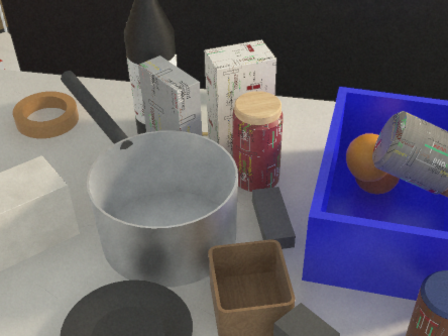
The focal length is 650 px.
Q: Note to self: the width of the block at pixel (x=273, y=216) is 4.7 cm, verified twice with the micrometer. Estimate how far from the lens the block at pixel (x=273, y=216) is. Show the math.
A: True size = 4.7 cm (your figure)
Opposite edges: (258, 223), (288, 214)
Apparent size = √((288 - 258)² + (223 - 214)²) = 31 px
Distance from the camera = focal length · true size / apparent size = 650 · 4.7 / 31 = 98.5 cm
